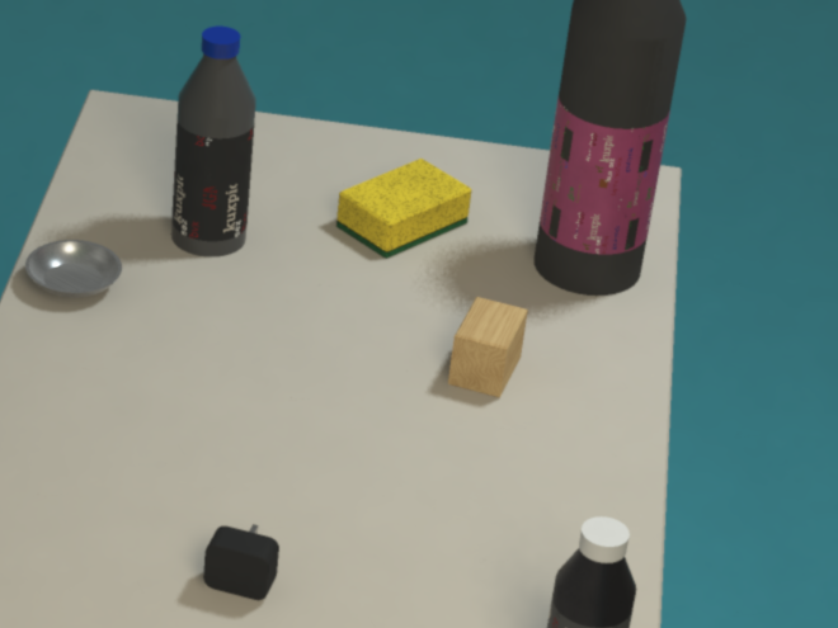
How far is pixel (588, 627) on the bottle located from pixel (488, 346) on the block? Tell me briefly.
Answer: approx 0.37 m
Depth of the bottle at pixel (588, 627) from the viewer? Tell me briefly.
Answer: I'd estimate 1.65 m.
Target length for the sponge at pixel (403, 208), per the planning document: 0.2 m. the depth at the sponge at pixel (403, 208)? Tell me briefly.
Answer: I'd estimate 2.14 m.
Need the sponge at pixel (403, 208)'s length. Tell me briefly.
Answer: About 0.11 m.
